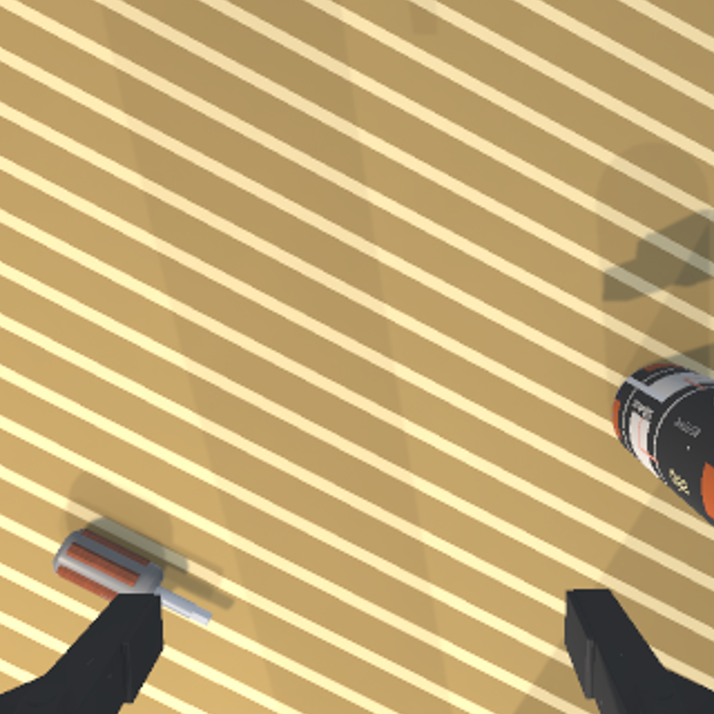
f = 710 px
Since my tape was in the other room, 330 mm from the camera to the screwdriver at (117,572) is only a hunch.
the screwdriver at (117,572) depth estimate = 374 mm.
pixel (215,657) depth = 403 mm.
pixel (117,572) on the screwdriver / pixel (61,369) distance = 108 mm.
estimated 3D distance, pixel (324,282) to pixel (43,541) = 207 mm.
